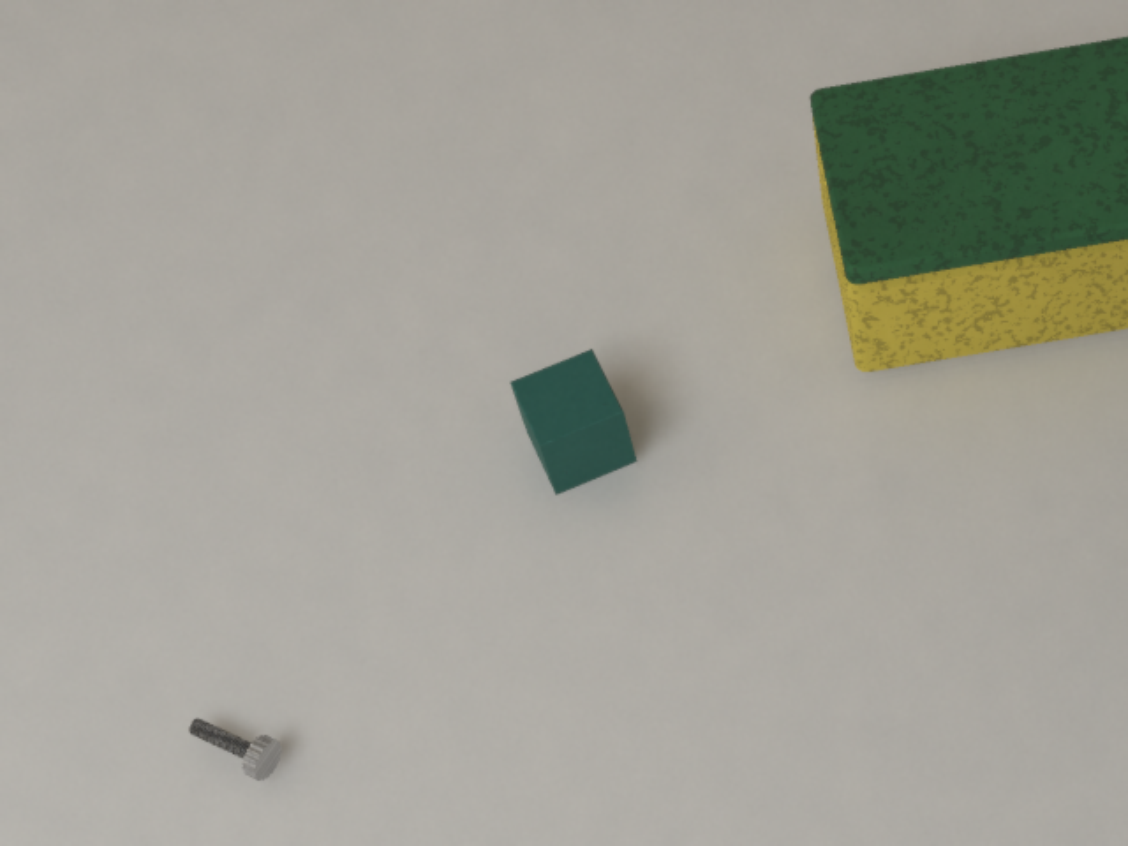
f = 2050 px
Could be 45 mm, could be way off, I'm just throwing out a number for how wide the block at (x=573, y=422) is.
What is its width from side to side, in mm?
22 mm.
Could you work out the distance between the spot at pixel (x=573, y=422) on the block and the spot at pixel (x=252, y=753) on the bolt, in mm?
103 mm.
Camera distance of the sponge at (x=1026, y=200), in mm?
475 mm.
